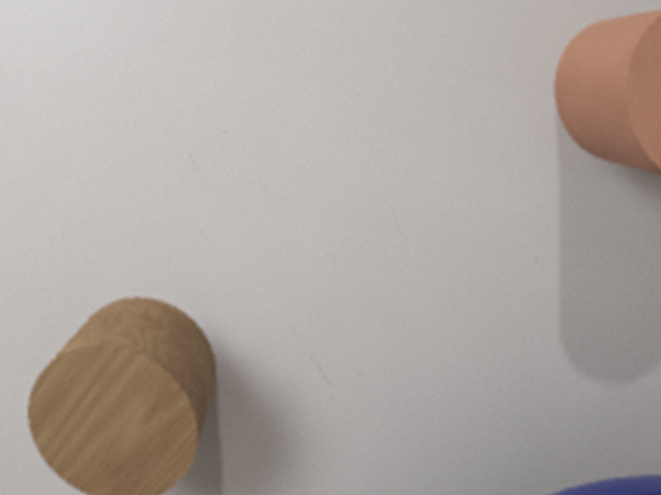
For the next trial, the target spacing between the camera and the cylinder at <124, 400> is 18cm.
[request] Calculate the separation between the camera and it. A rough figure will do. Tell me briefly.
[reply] Maybe 20cm.
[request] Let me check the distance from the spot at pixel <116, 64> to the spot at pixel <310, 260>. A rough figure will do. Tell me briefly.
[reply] ~10cm
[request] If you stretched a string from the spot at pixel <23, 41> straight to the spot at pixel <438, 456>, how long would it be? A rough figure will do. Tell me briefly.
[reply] roughly 22cm
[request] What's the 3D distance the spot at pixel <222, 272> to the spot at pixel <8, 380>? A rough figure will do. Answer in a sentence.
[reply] It comes to 10cm.
